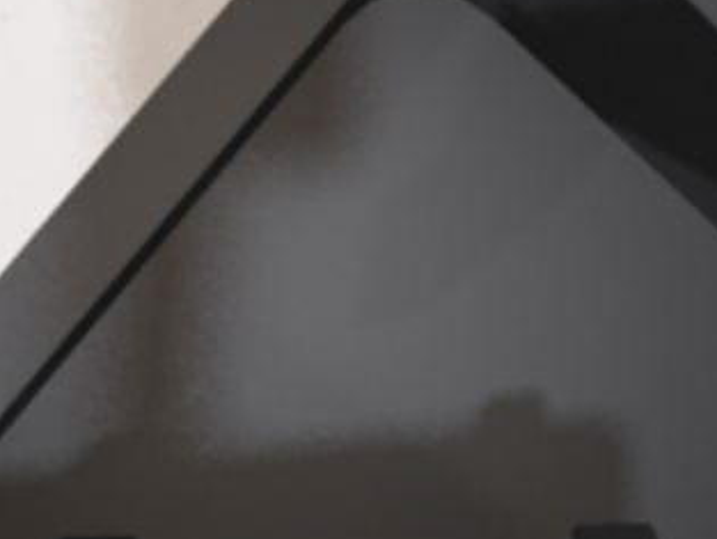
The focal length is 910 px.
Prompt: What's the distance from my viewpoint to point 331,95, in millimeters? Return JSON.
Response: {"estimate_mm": 134}

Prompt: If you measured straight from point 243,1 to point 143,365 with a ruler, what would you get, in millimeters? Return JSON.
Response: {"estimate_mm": 68}

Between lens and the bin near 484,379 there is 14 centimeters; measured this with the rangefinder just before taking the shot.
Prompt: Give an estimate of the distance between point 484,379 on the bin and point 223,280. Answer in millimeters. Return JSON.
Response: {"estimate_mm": 42}

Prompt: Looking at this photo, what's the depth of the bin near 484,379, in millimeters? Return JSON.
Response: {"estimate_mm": 140}

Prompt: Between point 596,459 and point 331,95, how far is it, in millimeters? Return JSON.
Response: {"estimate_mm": 71}

